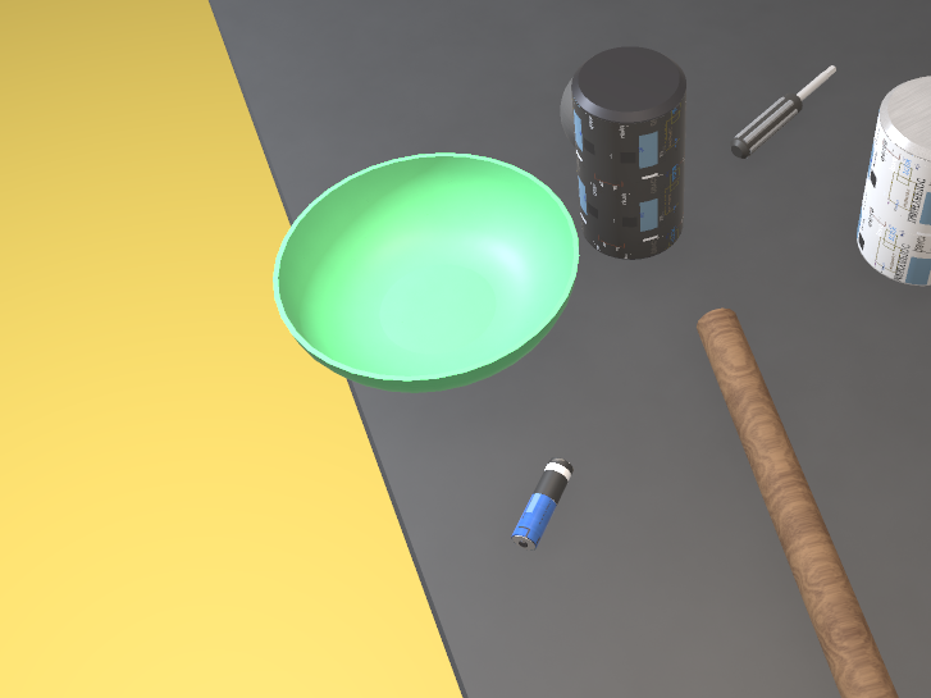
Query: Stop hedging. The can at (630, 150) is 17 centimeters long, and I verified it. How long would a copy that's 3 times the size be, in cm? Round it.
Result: That would be 51 centimeters.
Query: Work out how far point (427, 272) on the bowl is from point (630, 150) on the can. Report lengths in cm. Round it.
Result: 21 centimeters
